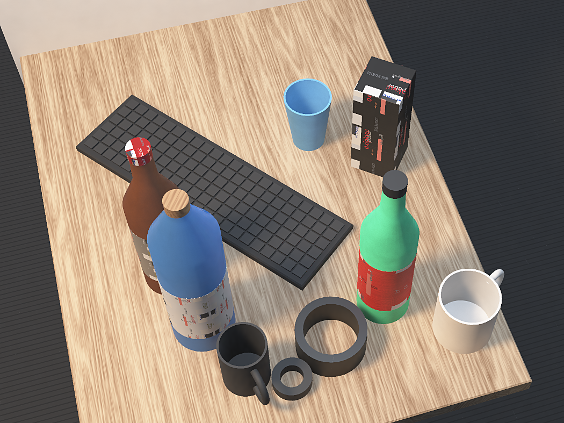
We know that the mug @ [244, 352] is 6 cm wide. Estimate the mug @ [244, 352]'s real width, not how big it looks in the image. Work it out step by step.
Physical size ≈ 6.0 cm (given)
No estimate is needed, so the answer is 6.0 cm.
